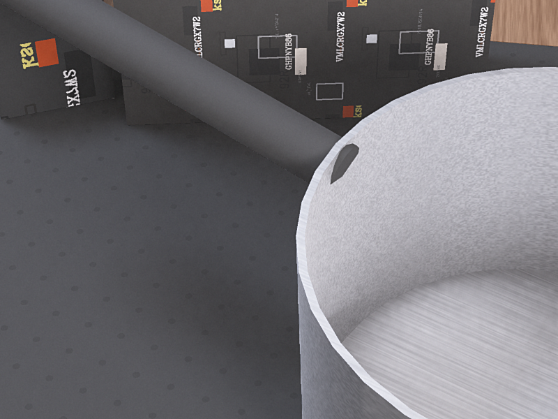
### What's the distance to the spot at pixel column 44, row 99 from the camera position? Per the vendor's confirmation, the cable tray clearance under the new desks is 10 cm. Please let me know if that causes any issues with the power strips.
68.6 cm

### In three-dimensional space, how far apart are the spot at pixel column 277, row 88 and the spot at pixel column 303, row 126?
17.3 cm

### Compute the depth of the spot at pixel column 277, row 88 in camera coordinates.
67.1 cm

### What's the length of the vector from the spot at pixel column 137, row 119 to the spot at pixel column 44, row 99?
5.1 cm

